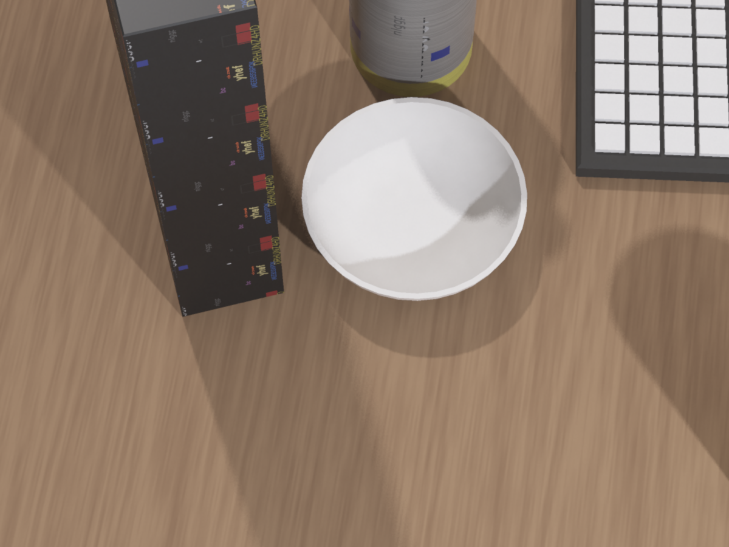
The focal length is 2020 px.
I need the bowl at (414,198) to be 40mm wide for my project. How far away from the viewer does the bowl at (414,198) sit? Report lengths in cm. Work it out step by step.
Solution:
Real size ≈ 11.9 cm
Opposite edges: (339, 123), (489, 273)
Apparent size = √((489 − 339)² + (273 − 123)²) = 212 px
Distance = focal length × real size ÷ apparent size = 2020 × 11.9 ÷ 212 = 113.4 cm
